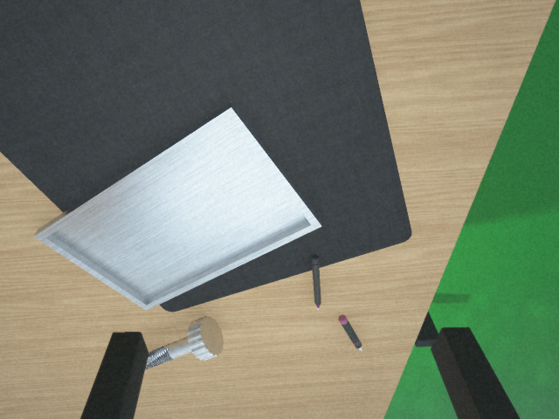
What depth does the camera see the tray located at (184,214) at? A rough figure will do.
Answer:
35 centimetres
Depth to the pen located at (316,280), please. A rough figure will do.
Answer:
42 centimetres
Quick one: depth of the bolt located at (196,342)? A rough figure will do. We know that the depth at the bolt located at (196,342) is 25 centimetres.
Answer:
25 centimetres
